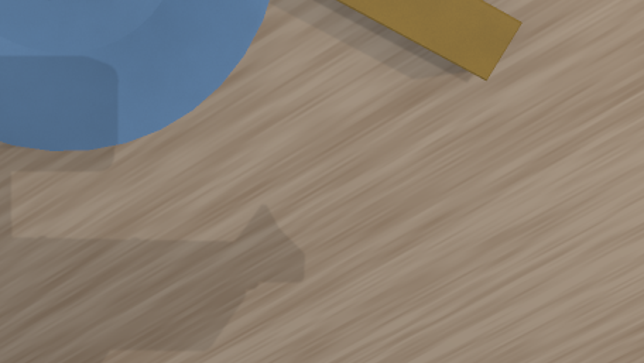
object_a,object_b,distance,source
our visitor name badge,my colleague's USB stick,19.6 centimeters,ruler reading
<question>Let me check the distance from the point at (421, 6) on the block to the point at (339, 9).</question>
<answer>4.2 centimeters</answer>
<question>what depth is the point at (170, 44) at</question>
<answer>37.8 centimeters</answer>
